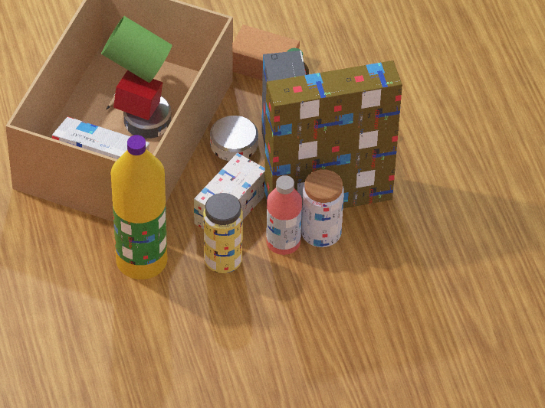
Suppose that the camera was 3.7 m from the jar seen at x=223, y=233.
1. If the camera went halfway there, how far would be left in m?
1.85 m.
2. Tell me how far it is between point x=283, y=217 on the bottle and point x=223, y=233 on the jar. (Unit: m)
0.1 m.
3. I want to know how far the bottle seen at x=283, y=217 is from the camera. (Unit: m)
3.74 m.
